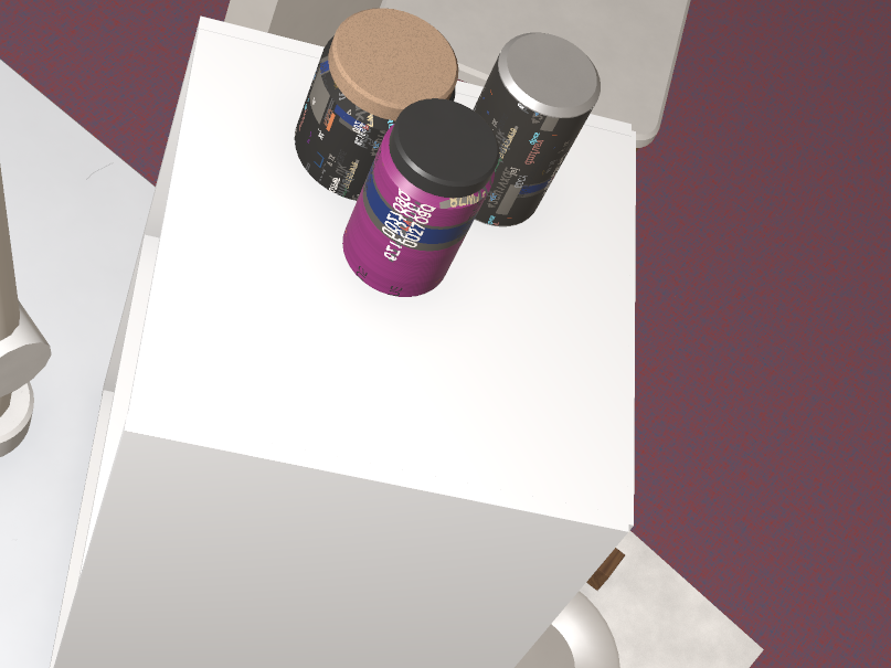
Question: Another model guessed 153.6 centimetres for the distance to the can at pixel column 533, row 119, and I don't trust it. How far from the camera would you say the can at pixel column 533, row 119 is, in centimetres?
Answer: 108.9

